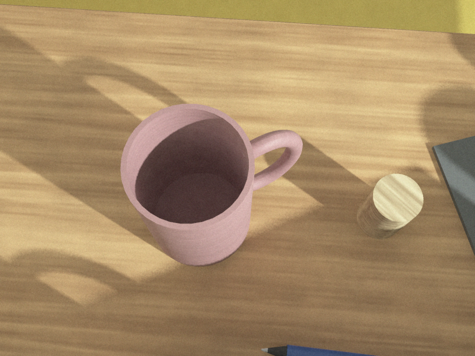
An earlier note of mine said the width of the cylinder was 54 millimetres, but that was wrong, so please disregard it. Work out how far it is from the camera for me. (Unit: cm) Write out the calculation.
Physical size ≈ 2.9 cm
Edge pixels: (372, 189), (406, 224)
Apparent size = √((406 − 372)² + (224 − 189)²) = 49 px
Focal length ≈ 560 px
Distance = focal length × physical size / apparent size = 560 × 2.9 / 49 = 33.1 cm
